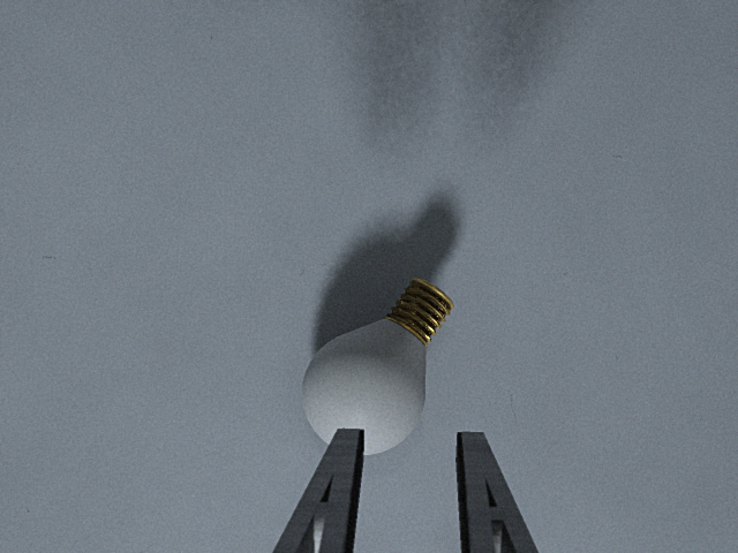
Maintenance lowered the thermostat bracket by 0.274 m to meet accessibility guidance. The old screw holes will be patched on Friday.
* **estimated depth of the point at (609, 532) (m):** 0.254
